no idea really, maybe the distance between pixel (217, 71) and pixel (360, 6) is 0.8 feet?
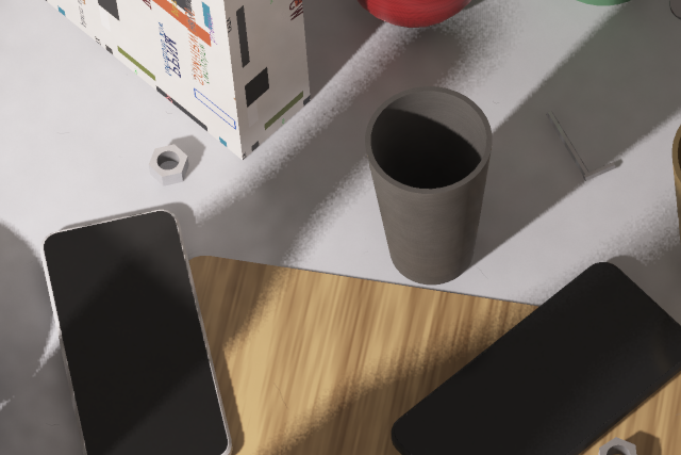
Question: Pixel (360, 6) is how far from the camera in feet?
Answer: 6.3

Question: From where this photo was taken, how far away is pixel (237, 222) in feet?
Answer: 6

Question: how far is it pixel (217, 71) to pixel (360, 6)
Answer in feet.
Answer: 0.5

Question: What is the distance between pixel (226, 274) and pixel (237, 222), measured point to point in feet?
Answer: 0.1

